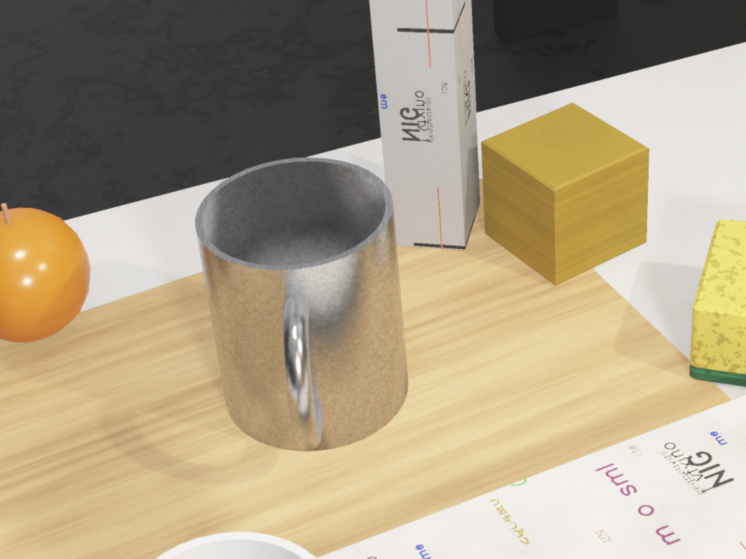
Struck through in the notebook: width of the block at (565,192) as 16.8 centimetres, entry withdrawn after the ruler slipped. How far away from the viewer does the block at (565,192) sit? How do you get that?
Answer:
Physical size: about 8.8 cm
Opposite edges: (485, 227), (649, 157)
Size in pixels = sqrt((649 - 485)^2 + (227 - 157)^2) = 178 px
Focal length: about 1590 px
Depth = focal length * physical size / size in pixels = 1590 * 8.8 / 178 = 78.6 cm
